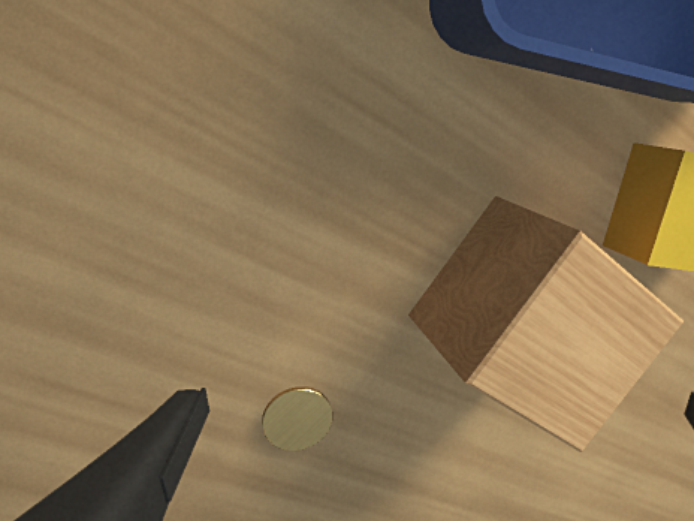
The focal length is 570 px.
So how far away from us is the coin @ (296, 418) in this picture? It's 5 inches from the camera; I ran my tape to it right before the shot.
5 inches.
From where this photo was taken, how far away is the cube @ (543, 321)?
3.8 inches.
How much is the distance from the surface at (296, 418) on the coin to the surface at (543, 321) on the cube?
Straight line: 2.4 inches.
